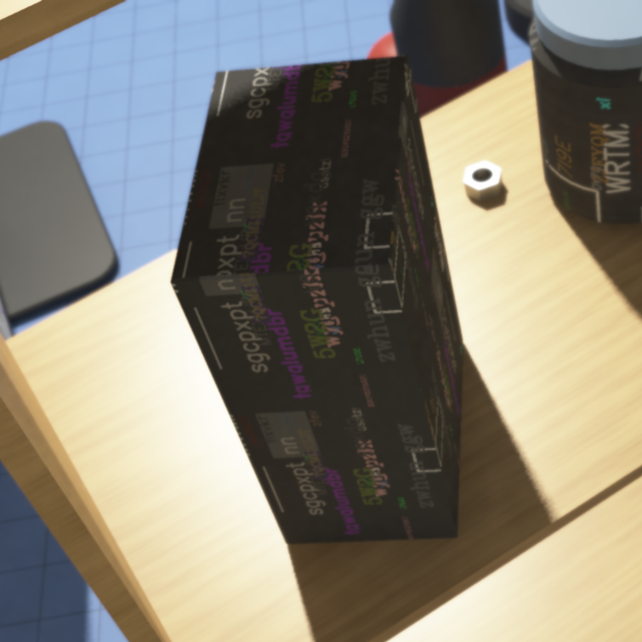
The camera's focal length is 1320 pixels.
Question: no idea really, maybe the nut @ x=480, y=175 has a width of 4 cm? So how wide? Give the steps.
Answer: Depth ≈ 61.0 cm
Opposite edges: (465, 184), (501, 178)
Span in the image = √((501 - 465)² + (184 - 178)²) = 36 px
Actual span = depth · span in the image / focal length = 61.0 · 36 / 1320 = 1.7 cm
